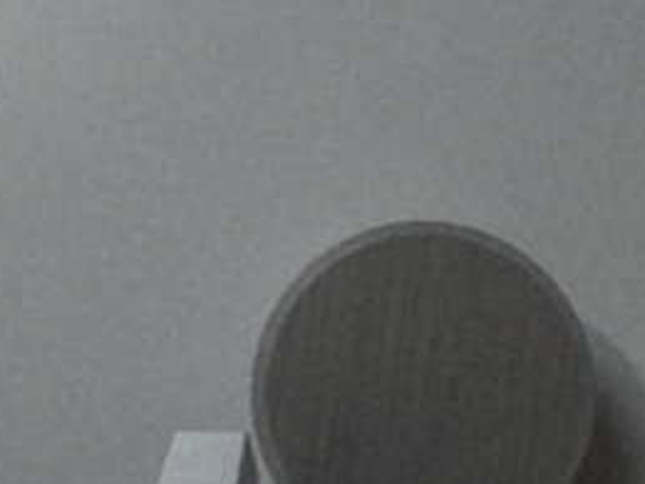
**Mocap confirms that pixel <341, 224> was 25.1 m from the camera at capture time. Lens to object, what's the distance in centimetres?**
About 25.1 centimeters, going by the photo. Is 25.1 m a typo?

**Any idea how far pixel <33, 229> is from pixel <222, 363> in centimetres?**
6.4 centimeters.

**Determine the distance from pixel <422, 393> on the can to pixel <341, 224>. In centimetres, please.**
6.2 centimeters.

